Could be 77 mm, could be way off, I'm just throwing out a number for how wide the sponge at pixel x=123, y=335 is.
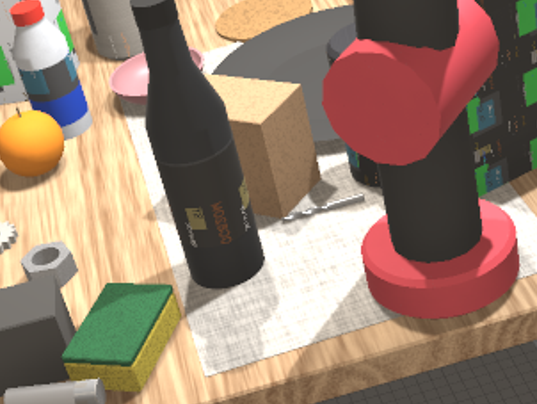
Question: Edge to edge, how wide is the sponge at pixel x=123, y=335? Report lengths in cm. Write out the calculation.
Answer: Depth ≈ 90.8 cm
Edges: (88, 314), (160, 353)
Size in the image = √((160 - 88)² + (353 - 314)²) = 82 px
Focal length ≈ 1240 px
True size = depth · size in the image / focal length = 90.8 · 82 / 1240 = 6.0 cm
